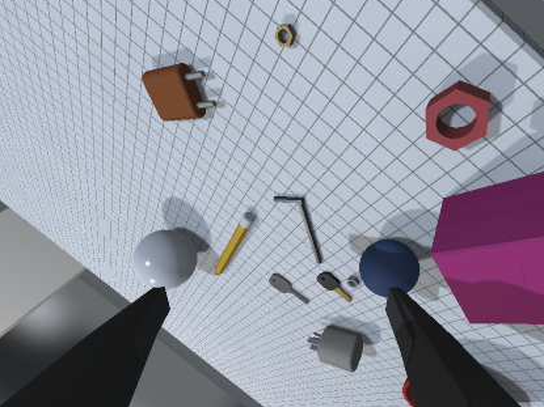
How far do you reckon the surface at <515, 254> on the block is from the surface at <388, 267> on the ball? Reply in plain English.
~7.4 cm

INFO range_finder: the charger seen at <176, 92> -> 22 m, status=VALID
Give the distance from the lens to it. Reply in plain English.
That 22 m doesn't fit this picture. I'd estimate 22.1 cm.

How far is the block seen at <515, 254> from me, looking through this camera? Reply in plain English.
12 cm or so.

